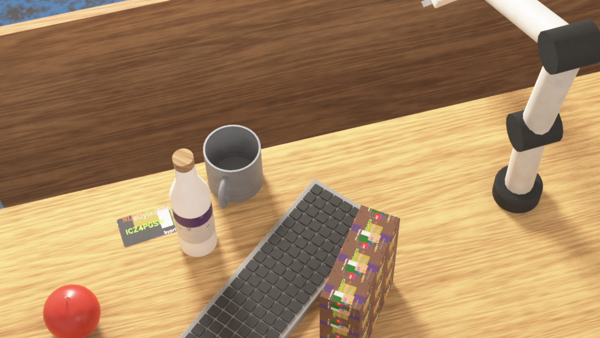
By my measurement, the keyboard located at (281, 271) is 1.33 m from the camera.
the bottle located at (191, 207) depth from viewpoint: 1.26 m
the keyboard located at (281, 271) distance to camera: 1.33 m
